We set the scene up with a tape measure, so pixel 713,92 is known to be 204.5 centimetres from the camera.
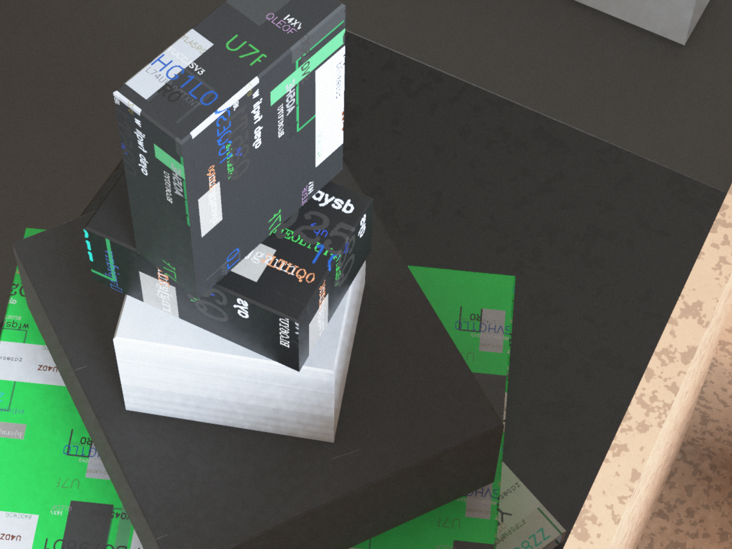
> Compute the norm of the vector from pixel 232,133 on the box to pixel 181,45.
It comes to 3 centimetres.
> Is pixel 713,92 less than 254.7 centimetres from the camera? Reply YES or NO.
YES.
